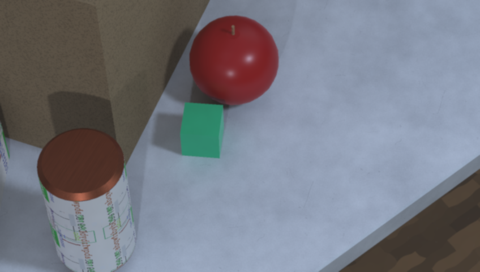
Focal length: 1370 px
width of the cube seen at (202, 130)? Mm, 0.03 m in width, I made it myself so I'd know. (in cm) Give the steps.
True size = 3.0 cm (given)
So the width is 3.0 cm.
